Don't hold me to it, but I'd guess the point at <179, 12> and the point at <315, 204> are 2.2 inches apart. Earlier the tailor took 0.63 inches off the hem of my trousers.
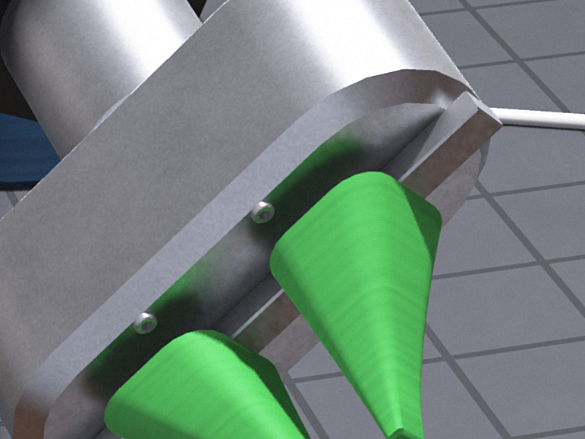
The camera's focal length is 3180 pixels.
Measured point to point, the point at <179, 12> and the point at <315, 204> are 3.1 inches apart.
